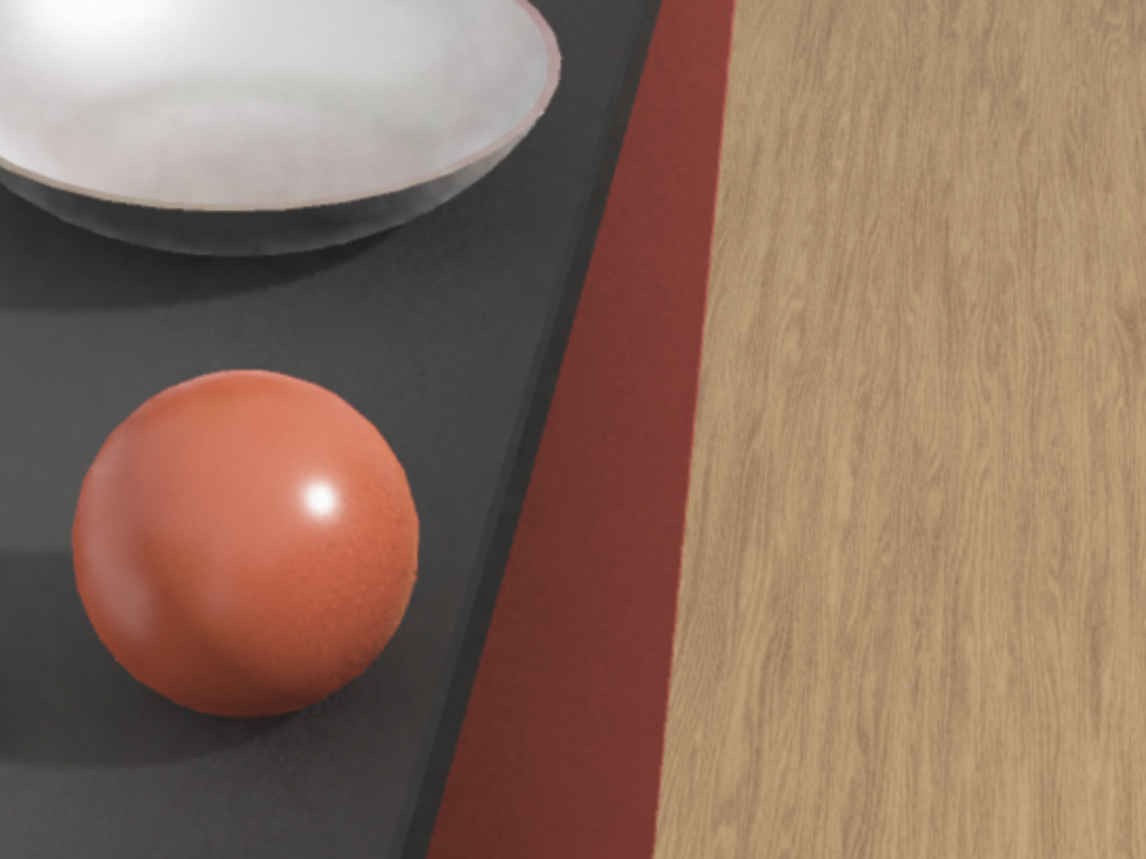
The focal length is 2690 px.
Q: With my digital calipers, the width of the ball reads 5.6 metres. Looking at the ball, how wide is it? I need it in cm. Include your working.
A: 5.6 metres can't be right, so I'll go by the picture.
Distance from the camera ≈ 50.6 cm
Endpoints: (124, 665), (368, 421)
Span in pixels = √((368 - 124)² + (665 - 421)²) = 345 px
True span = distance from the camera × span in pixels / focal length = 50.6 × 345 / 2690 = 6.5 cm
